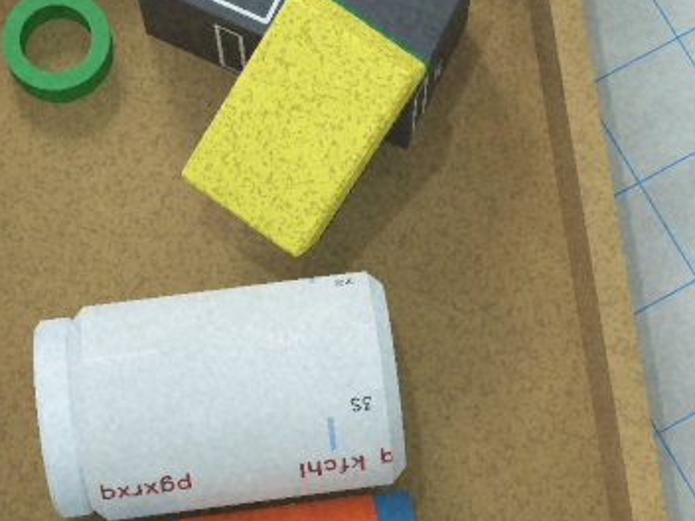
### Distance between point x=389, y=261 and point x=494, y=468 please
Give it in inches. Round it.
4

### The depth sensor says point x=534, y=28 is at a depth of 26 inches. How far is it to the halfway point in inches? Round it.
13

